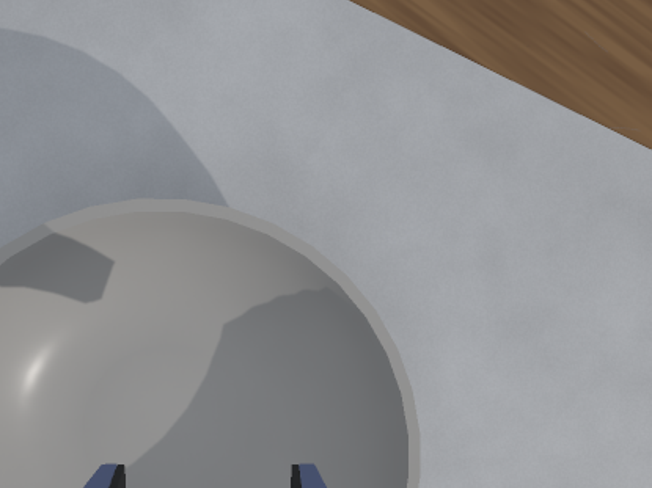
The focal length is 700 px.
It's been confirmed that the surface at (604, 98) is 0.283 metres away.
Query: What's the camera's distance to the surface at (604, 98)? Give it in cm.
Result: 28.3 centimetres.
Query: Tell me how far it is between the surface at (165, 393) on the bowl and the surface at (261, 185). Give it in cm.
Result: 8.3 centimetres.
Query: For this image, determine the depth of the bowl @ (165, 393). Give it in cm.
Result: 24.3 centimetres.
